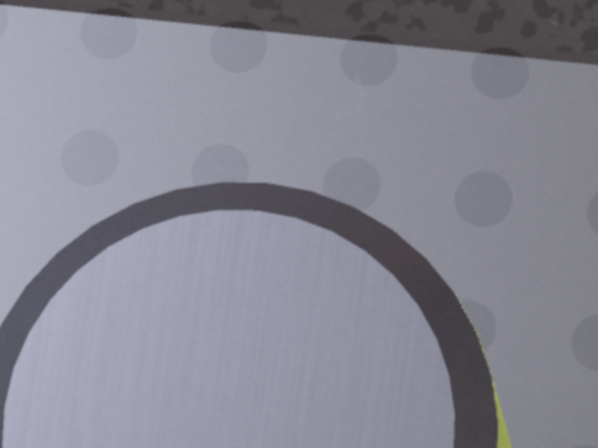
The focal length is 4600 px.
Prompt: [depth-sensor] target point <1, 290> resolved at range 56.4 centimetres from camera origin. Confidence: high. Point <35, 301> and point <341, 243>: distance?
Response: 3 centimetres

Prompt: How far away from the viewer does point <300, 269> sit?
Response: 43 centimetres

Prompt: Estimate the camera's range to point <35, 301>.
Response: 43.4 centimetres

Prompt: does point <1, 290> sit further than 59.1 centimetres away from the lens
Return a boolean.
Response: false

